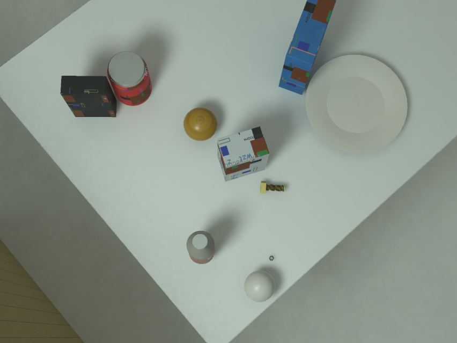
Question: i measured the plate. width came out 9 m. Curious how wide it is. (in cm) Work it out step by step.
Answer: 9 m can't be right, so I'll go by the picture.
Distance ~ 179.3 cm
Edge pixels: (306, 103), (406, 103)
Apparent size = 406 - 306 = 100 px
Focal length ~ 770 px
Actual size = distance * apparent size / focal length = 179.3 * 100 / 770 = 23.3 cm
